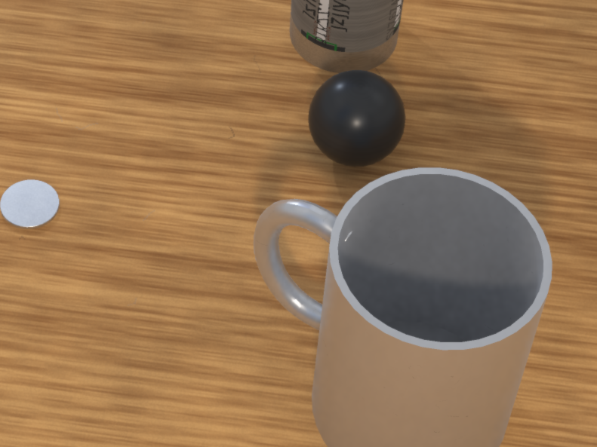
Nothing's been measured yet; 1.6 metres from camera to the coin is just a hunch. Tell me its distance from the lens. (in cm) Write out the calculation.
Physical size: about 2.6 cm
Endpoints: (0, 204), (59, 204)
Size in pixels = 59 - 0 = 59 px
Focal length: about 1630 px
Depth = focal length * physical size / size in pixels = 1630 * 2.6 / 59 = 71.8 cm
